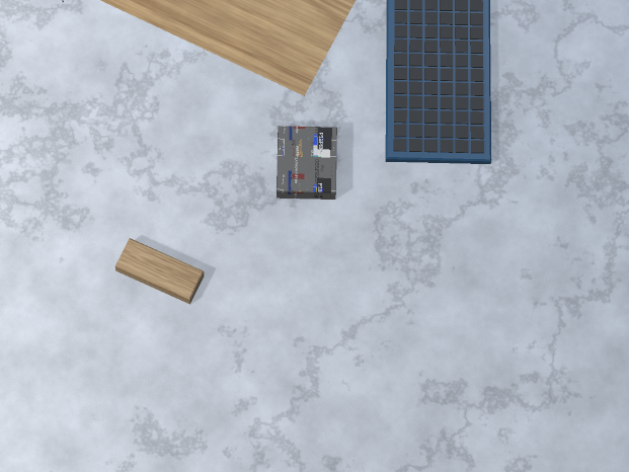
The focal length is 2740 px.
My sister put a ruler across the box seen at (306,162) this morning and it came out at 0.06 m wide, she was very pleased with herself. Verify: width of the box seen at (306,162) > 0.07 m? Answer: No
